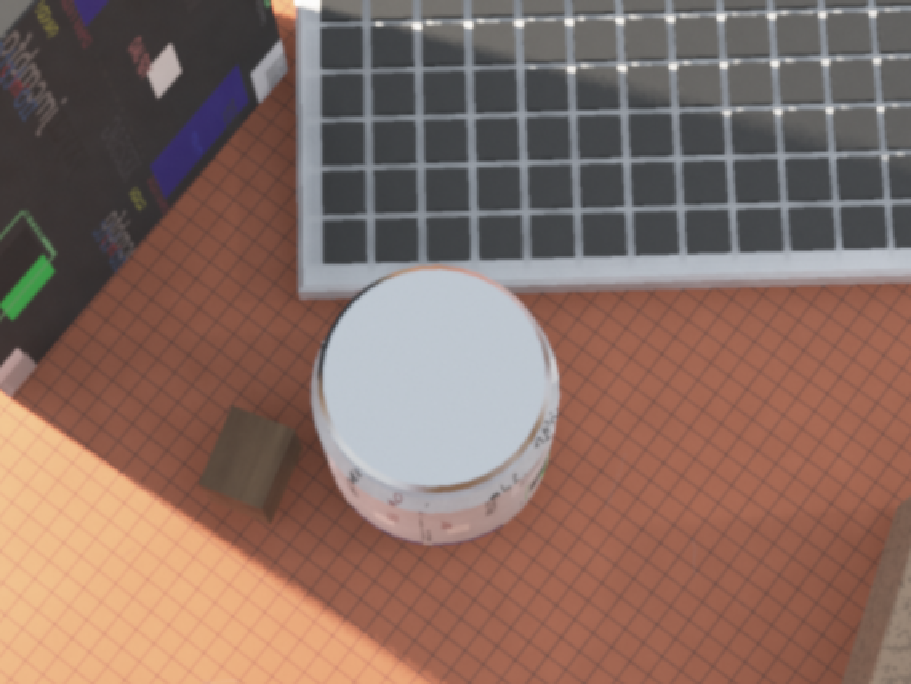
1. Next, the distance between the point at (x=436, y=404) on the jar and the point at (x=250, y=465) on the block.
3.5 inches
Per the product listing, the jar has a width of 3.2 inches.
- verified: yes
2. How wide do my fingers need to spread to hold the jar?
3.2 inches
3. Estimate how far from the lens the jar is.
25.2 inches
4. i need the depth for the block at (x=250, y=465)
27.5 inches
